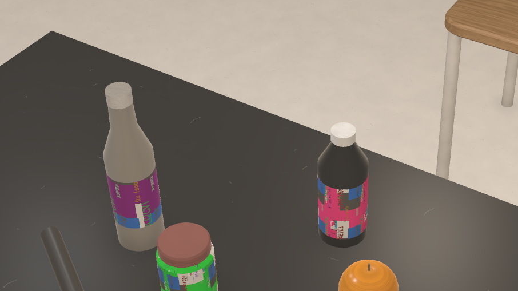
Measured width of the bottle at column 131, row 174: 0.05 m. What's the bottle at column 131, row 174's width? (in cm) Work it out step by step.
Real size = 5.0 cm (as stated)
So the width is 5.0 cm.
